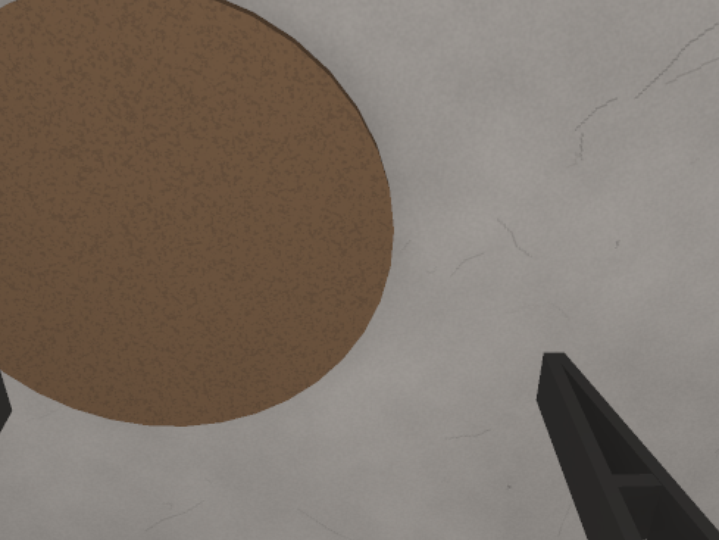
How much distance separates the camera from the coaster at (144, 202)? Approximately 5.7 inches.
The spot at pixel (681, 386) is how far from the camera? Maybe 7 inches.
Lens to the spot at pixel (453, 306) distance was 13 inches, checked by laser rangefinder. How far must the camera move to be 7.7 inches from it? It works out to 5.3 inches.
